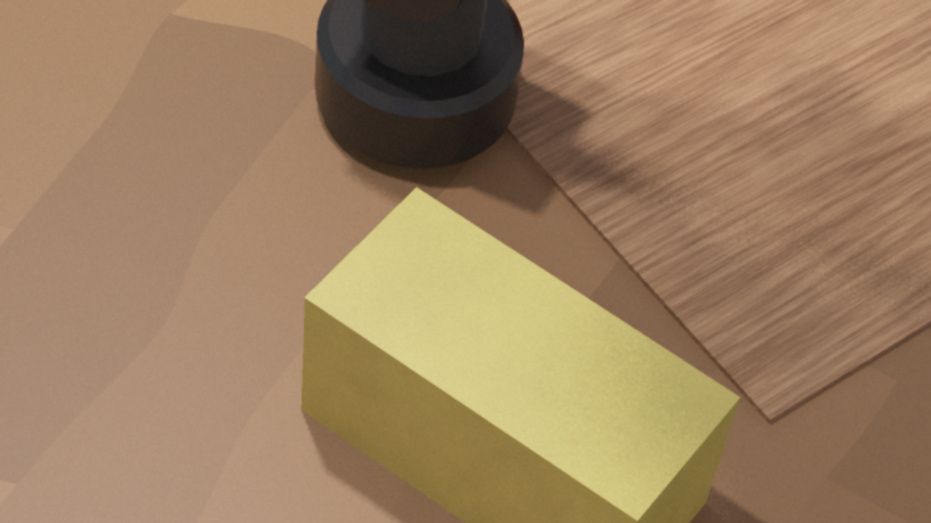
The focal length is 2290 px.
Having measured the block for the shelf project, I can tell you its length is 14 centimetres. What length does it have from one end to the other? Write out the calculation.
Real span = 14.0 cm (as stated)
No estimate is needed, so the answer is 14.0 cm.
